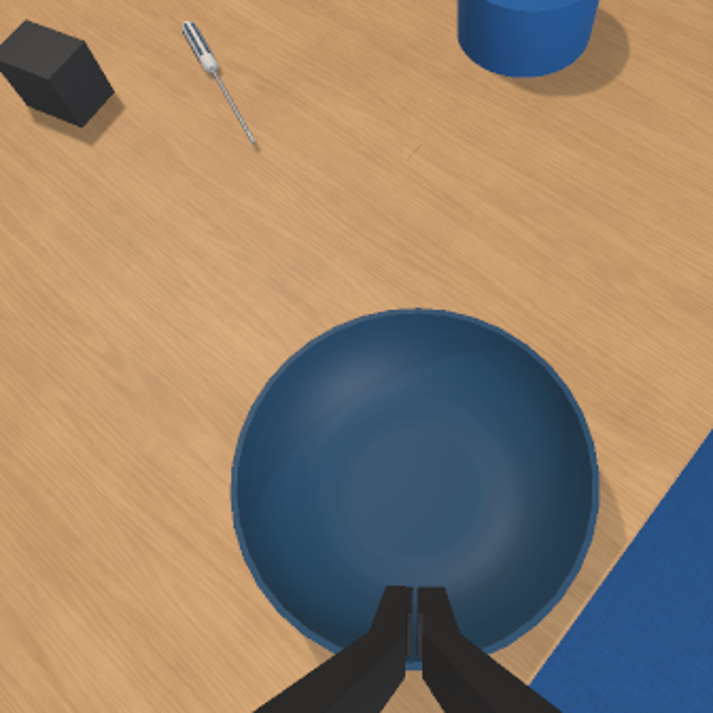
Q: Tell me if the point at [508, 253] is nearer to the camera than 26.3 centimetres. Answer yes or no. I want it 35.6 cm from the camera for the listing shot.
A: no
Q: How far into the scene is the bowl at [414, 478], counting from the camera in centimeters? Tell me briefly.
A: 30.6 centimetres, roughly.
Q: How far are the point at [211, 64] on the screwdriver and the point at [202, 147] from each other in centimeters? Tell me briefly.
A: It comes to 6.8 centimetres.
